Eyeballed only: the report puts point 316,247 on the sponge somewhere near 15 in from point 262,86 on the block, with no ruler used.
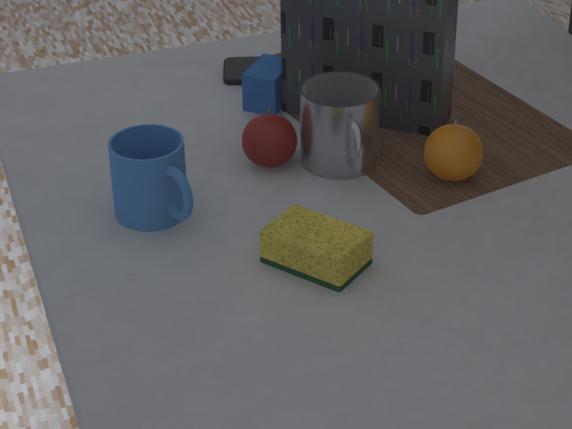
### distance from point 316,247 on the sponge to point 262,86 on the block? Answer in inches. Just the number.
13.9

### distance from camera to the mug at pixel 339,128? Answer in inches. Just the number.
53.1

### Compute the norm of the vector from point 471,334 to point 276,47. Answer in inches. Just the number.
26

